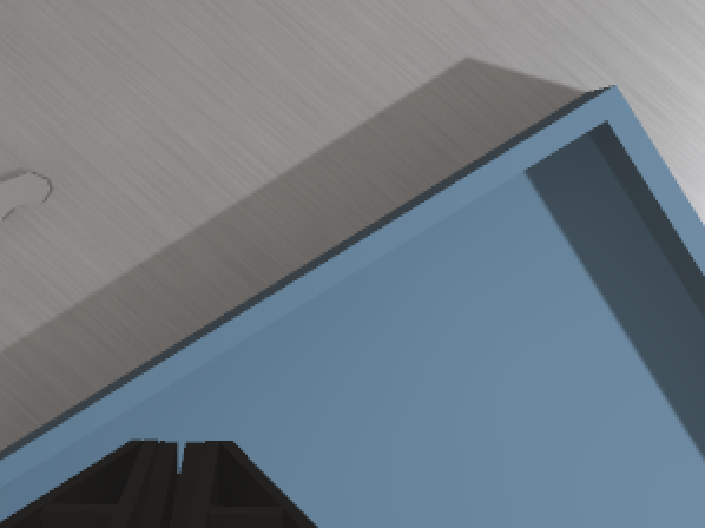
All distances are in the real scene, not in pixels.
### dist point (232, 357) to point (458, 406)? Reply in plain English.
In the real scene, point (232, 357) and point (458, 406) are separated by 5 cm, point to point.

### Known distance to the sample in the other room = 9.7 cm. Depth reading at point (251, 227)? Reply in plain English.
Point (251, 227) sits 22.7 cm from the camera.

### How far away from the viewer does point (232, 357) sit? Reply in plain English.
The camera sees point (232, 357) at a depth of 22.8 cm.

